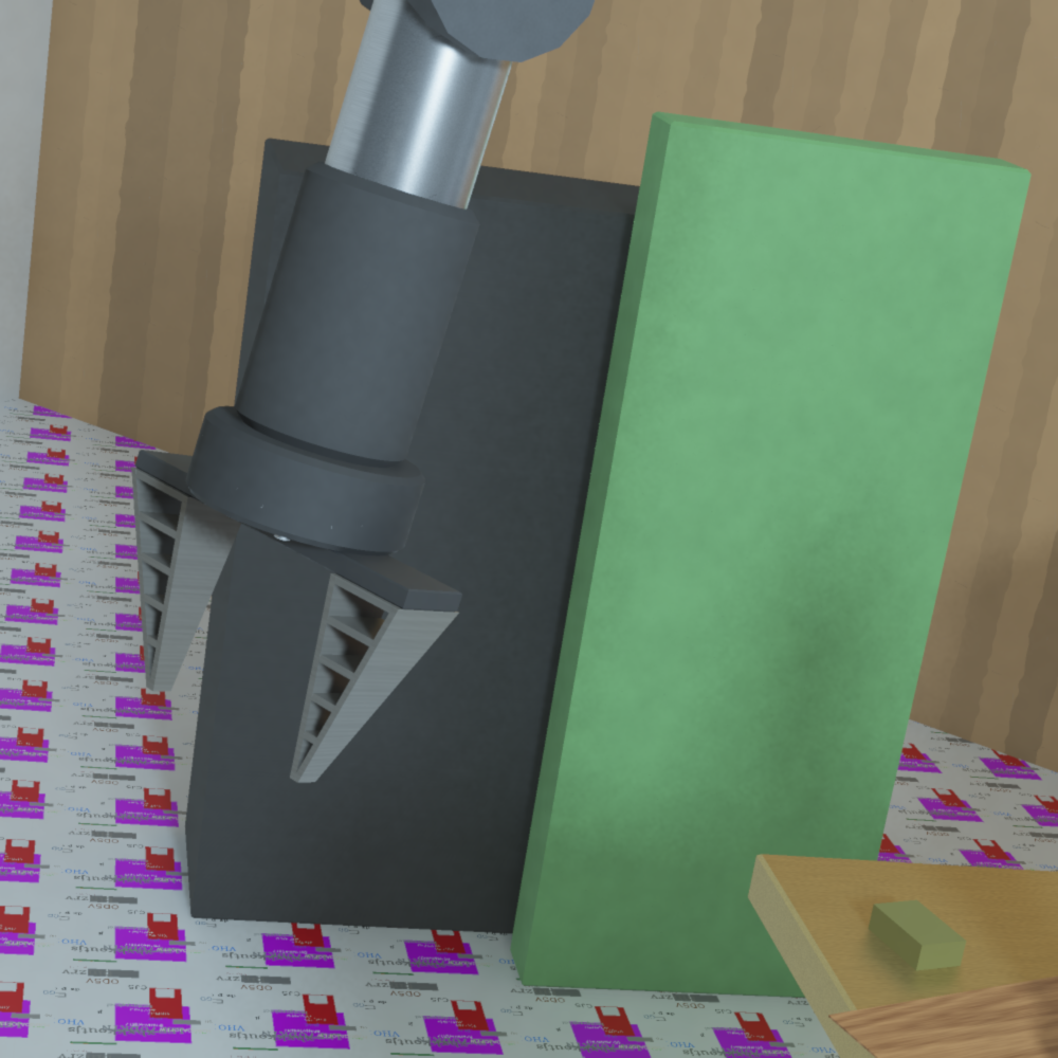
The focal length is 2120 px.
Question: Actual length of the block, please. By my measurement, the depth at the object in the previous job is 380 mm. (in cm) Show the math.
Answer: Distance from the camera ~ 105.1 cm
Edge pixels: (878, 903), (953, 965)
Span in pixels = sqrt((953 - 878)**2 + (965 - 903)**2) = 97 px
Actual span = distance from the camera * span in pixels / focal length = 105.1 * 97 / 2120 = 4.8 cm
